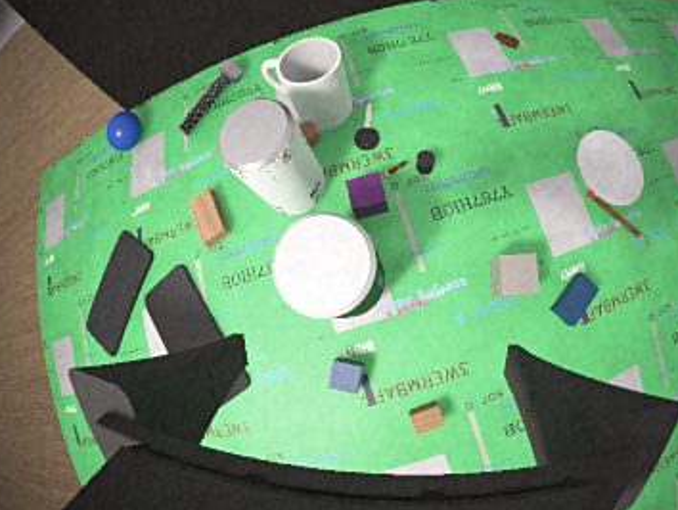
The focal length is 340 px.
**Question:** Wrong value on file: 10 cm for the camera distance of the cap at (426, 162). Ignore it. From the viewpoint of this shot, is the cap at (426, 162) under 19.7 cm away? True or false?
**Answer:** False.

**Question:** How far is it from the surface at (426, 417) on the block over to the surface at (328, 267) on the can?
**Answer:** About 16.8 cm.

